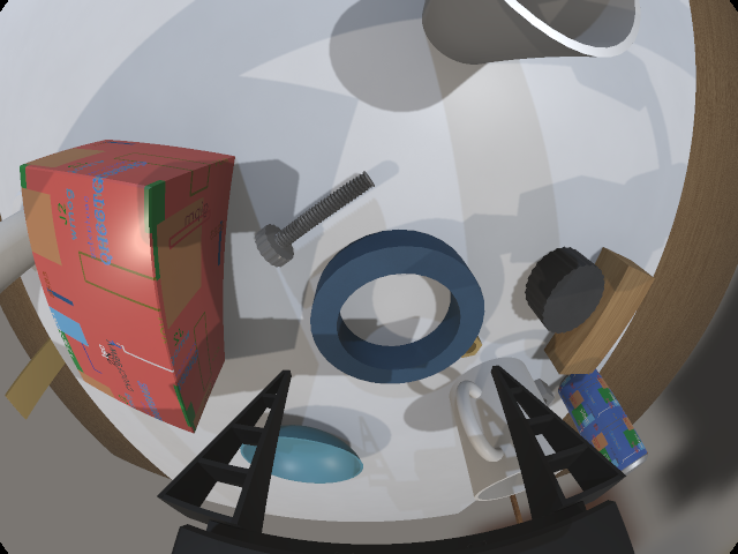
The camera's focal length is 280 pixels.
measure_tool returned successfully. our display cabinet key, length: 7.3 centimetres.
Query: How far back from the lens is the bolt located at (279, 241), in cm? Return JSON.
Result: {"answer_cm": 14.6}
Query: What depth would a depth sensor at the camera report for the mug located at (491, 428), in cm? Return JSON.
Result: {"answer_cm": 17.3}
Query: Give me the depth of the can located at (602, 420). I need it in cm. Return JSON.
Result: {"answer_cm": 18}
